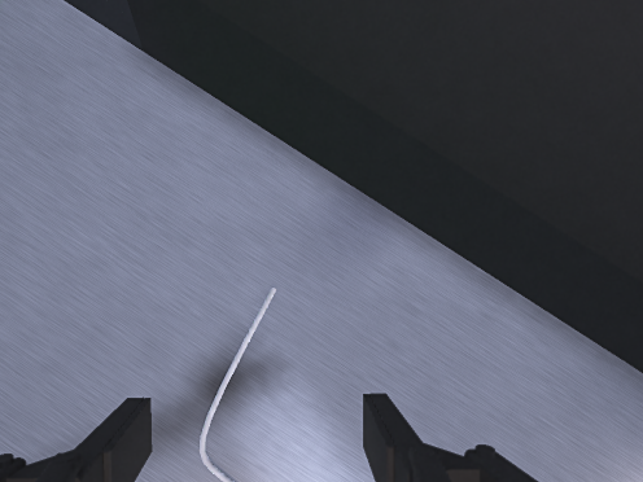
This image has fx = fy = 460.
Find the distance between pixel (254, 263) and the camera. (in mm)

448

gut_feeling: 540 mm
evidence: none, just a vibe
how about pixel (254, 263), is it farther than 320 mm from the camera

Yes

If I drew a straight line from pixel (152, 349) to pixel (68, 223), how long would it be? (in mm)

147

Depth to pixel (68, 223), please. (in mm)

425

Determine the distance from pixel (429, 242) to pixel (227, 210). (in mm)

212

